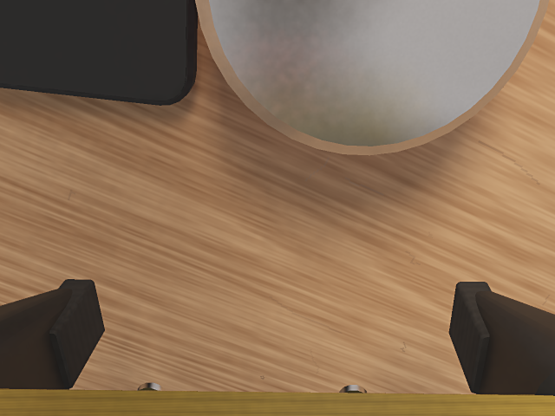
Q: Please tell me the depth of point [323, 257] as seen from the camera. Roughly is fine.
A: Approximately 0.19 meters.
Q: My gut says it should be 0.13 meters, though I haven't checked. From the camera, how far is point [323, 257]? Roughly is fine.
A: Approximately 0.19 meters.
